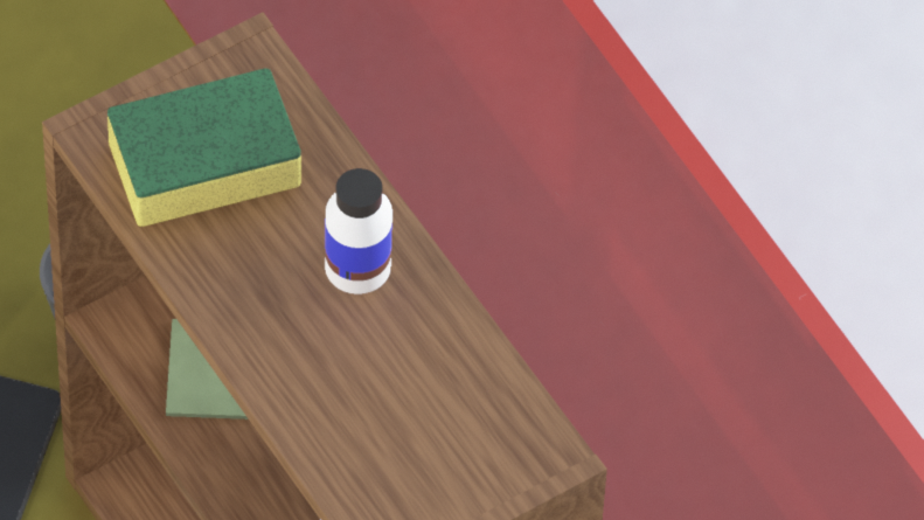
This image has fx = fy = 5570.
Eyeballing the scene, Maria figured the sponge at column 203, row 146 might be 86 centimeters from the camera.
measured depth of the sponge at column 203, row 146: 363 centimeters
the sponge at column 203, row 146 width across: 8 centimeters
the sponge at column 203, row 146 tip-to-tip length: 12 centimeters
